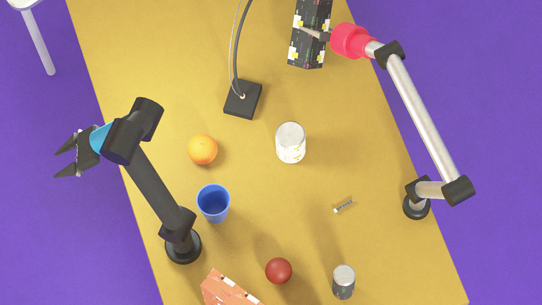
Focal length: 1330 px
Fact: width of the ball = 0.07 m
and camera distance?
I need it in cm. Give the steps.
Real size ~ 7.0 cm, as given
Edge pixels: (265, 270), (291, 270)
Size in pixels = 291 - 265 = 26 px
Distance from the camera = focal length * real size / size in pixels = 1330 * 7.0 / 26 = 358.1 cm
